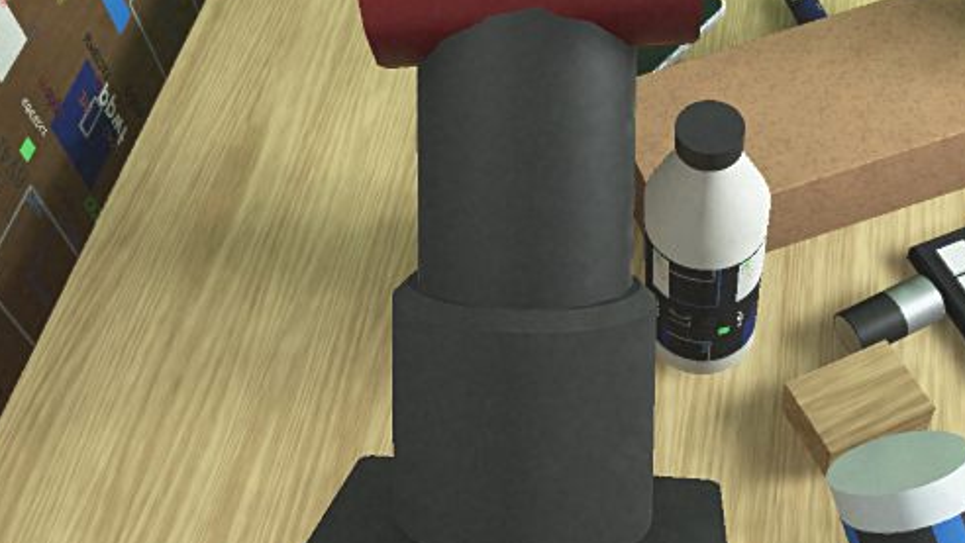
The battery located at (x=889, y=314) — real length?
2.2 in
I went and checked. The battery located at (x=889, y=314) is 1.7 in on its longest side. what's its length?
1.7 in
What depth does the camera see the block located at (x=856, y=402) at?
18.5 in
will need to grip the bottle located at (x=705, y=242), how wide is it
1.7 in
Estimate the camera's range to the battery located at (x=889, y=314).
19.4 in
